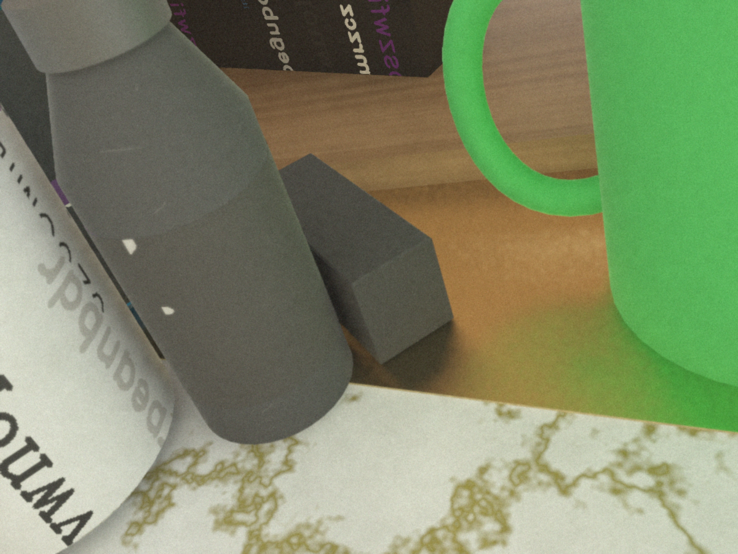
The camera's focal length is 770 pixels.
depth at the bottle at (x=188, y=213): 0.162 meters
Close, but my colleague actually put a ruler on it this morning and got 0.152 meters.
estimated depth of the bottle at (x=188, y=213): 0.152 meters
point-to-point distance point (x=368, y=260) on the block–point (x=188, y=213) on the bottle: 0.054 meters
